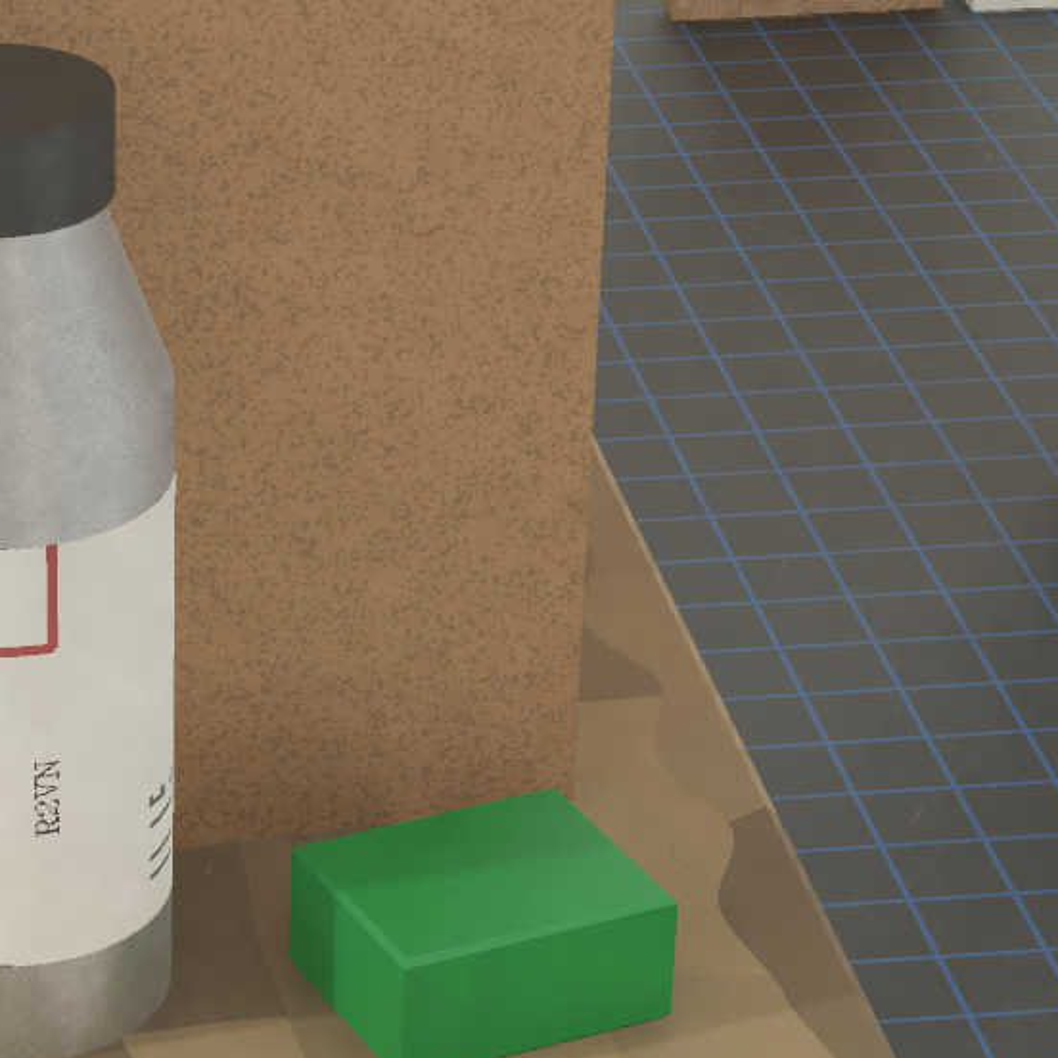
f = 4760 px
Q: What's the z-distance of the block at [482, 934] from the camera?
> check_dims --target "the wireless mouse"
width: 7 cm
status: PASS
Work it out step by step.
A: Real size ≈ 4.7 cm
Edges: (306, 976), (659, 887)
Size in pixels = √((659 − 306)² + (976 − 887)²) = 364 px
Depth = focal length × real size / size in pixels = 4760 × 4.7 / 364 = 61.5 cm
